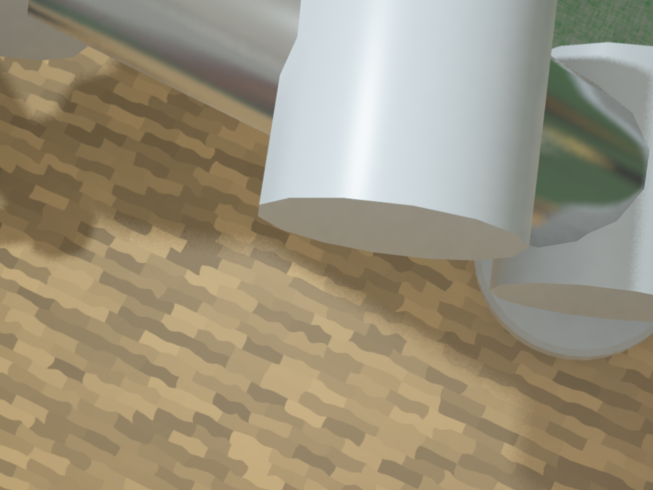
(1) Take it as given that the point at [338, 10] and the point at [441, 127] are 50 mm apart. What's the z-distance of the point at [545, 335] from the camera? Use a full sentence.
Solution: The depth of the point at [545, 335] is 565 mm.
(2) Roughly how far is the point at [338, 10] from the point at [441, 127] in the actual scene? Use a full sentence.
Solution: The straight-line distance between the point at [338, 10] and the point at [441, 127] is 50 mm.
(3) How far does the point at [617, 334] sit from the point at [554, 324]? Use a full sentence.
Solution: The vector from the point at [554, 324] to the point at [617, 334] has a length of 33 mm.
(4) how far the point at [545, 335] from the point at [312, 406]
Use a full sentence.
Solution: Taking depth into account, the point at [545, 335] and the point at [312, 406] are 139 mm apart.
